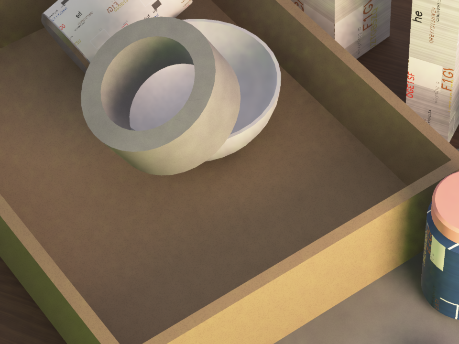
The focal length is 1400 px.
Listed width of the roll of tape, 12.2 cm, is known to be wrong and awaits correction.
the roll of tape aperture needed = 11.8 cm
